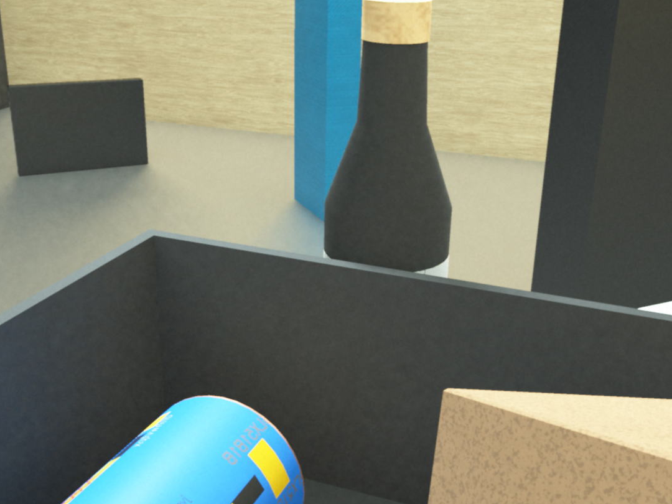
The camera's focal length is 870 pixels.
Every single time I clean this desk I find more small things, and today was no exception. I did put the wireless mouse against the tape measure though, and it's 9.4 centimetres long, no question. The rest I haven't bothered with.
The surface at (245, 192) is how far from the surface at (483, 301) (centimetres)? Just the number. 284.2
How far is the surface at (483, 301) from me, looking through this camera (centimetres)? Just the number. 36.5
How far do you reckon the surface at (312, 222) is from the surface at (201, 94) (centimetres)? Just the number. 144.8
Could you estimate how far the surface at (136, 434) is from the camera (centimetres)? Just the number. 42.8
